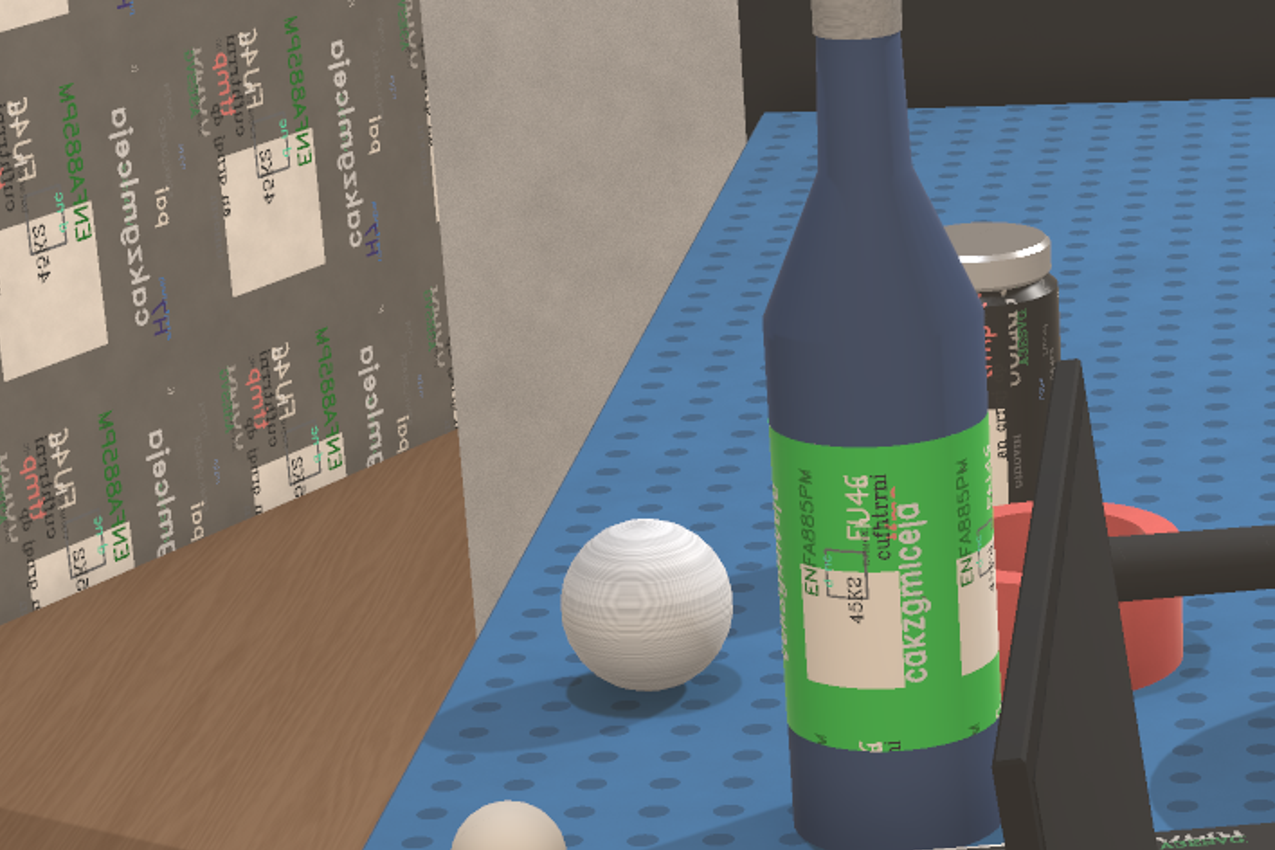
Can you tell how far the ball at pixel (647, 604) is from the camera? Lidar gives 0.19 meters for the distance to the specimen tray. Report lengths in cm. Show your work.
Real size ≈ 6.5 cm
Edges: (586, 544), (707, 665)
Apparent size = √((707 - 586)² + (665 - 544)²) = 171 px
Focal length ≈ 4290 px
Depth = focal length · real size / apparent size = 4290 · 6.5 / 171 = 163.1 cm
